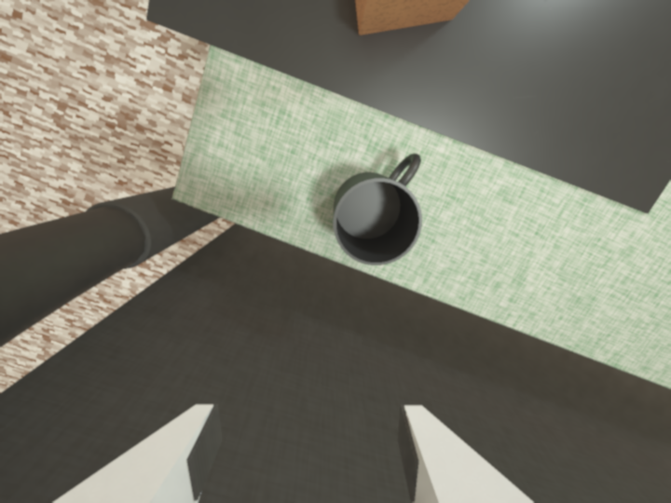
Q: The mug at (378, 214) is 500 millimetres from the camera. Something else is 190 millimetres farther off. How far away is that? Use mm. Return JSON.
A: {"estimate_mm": 690}
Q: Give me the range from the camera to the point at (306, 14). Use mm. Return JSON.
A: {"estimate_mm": 418}
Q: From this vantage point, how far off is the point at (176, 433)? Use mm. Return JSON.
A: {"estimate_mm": 121}
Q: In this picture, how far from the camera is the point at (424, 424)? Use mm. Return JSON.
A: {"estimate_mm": 126}
